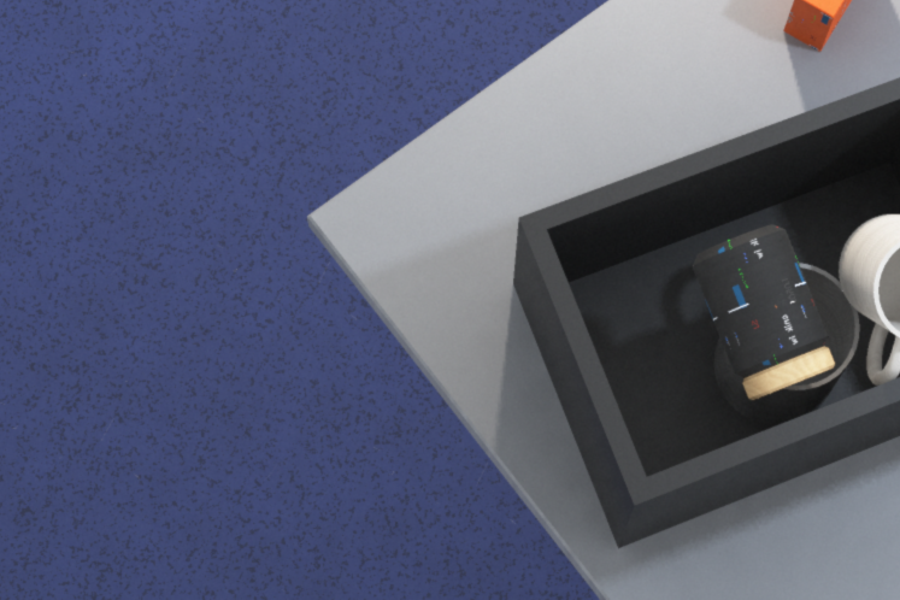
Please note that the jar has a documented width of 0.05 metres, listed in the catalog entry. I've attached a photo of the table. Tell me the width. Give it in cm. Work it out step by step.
True span ~ 5.0 cm (your figure)
No estimate is needed, so the answer is 5.0 cm.
